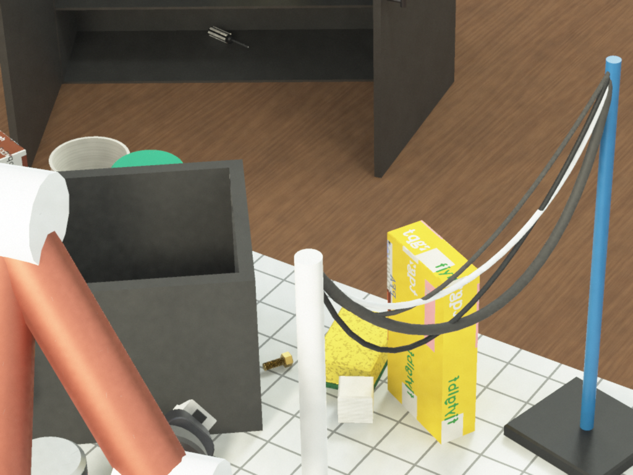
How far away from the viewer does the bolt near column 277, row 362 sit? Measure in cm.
The depth is 184 cm.

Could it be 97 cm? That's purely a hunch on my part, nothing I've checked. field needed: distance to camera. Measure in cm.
184 cm.

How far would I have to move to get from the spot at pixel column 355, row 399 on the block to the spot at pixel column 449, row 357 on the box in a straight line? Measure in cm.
That's roughly 11 cm.

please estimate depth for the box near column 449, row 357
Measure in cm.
170 cm or so.

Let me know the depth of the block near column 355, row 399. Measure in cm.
176 cm.

